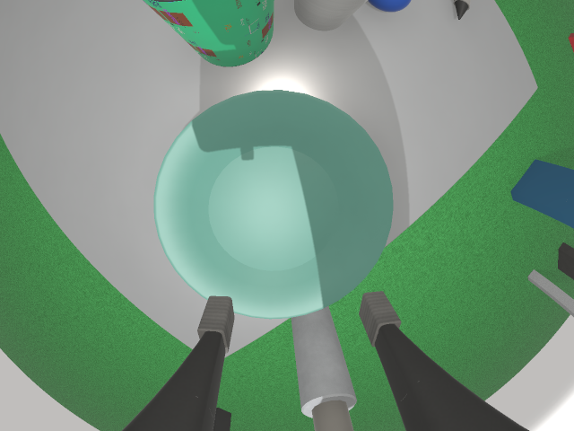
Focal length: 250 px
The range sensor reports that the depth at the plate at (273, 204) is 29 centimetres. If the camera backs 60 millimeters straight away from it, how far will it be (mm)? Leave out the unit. 350
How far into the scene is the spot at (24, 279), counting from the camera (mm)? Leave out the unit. 1379
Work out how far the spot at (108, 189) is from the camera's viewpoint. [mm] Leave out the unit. 274
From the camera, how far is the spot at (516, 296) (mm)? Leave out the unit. 1784
